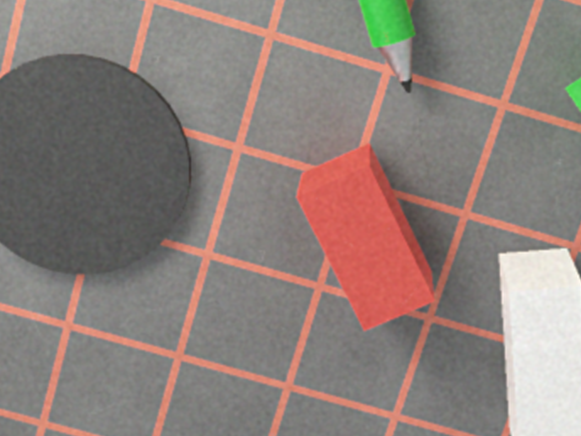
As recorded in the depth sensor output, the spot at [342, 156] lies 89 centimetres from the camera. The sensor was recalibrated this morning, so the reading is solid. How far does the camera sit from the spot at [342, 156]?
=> 89 centimetres
